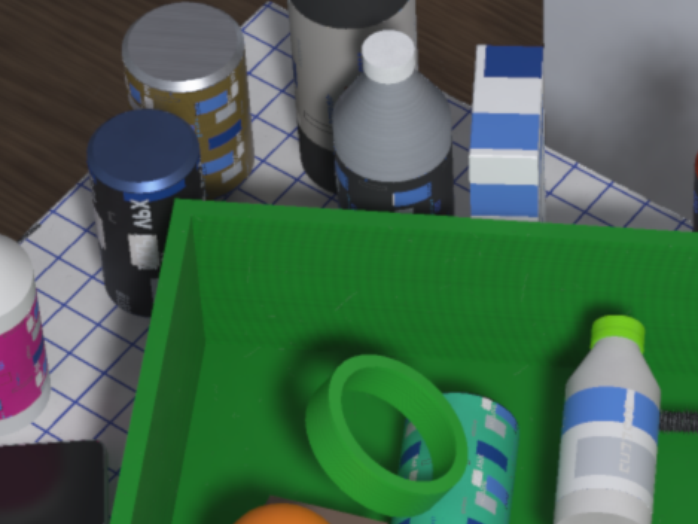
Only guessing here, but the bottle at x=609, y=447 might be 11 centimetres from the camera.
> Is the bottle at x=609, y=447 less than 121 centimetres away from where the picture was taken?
no
